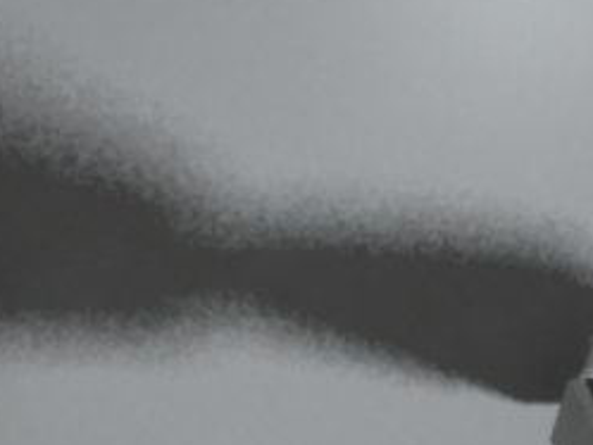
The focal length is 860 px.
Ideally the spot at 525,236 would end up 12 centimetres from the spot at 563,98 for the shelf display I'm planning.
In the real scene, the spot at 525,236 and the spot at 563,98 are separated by 2 centimetres, point to point.
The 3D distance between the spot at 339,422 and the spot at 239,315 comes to 3 centimetres.
